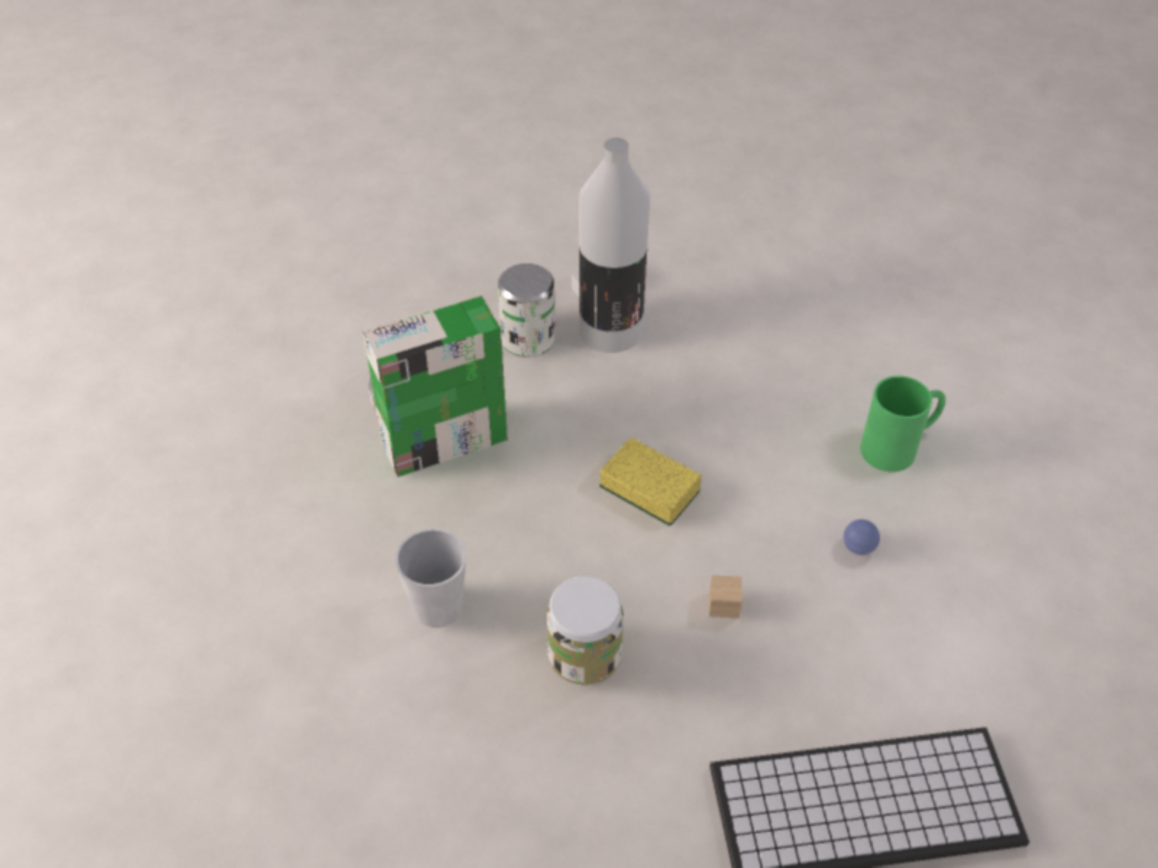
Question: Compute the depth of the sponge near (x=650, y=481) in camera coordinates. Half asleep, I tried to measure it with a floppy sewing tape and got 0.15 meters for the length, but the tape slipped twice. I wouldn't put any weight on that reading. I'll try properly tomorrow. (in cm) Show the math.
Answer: Real size ≈ 11.3 cm
Edge pixels: (610, 458), (689, 502)
Apparent size = √((689 − 610)² + (502 − 458)²) = 90 px
Focal length ≈ 1330 px
Depth = focal length × real size / apparent size = 1330 × 11.3 / 90 = 167.0 cm
